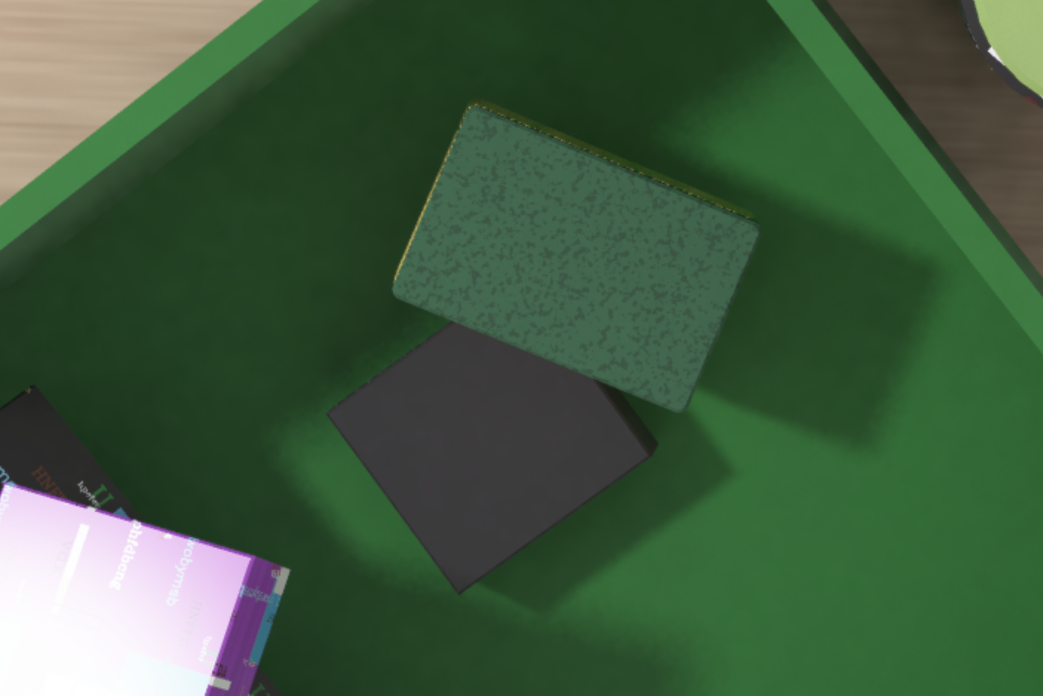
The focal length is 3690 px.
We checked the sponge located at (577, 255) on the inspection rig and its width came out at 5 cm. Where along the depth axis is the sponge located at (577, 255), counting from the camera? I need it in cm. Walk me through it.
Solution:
Actual size = 5.0 cm (from the question)
Edge pixels: (537, 353), (619, 157)
Size in the image = sqrt((619 - 537)^2 + (353 - 157)^2) = 212 px
Distance = focal length * actual size / size in the image = 3690 * 5.0 / 212 = 87.0 cm
